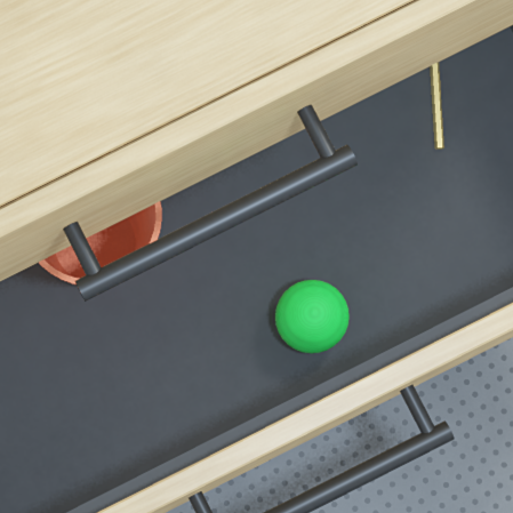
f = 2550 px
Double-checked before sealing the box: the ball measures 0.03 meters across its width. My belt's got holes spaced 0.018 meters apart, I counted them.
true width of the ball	0.03 meters
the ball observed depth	1.06 meters
